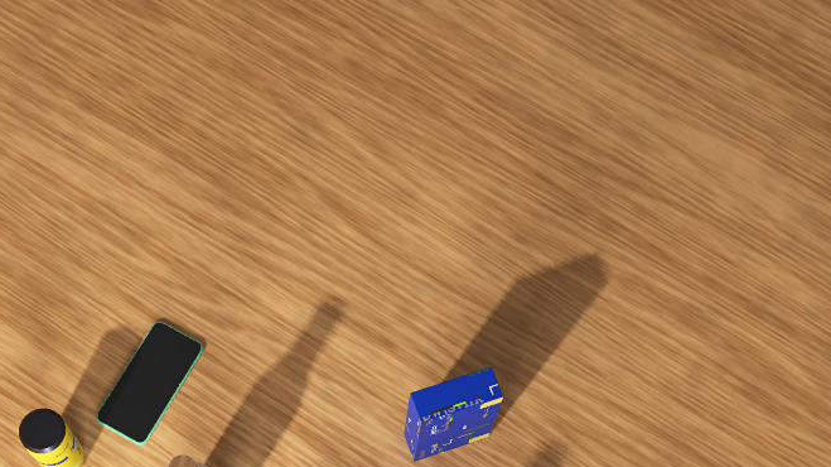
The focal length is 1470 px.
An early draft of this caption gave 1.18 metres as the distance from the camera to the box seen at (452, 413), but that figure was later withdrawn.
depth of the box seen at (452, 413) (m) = 1.62
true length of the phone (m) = 0.15
